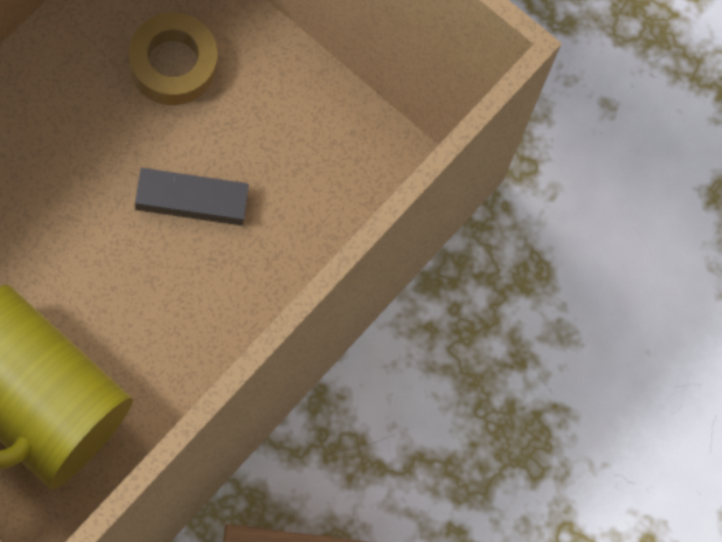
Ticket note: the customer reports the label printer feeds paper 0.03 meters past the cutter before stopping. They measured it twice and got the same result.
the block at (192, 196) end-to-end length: 0.07 meters.
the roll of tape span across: 0.05 meters.
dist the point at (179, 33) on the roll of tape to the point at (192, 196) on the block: 0.11 meters.
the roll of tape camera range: 1.45 meters.
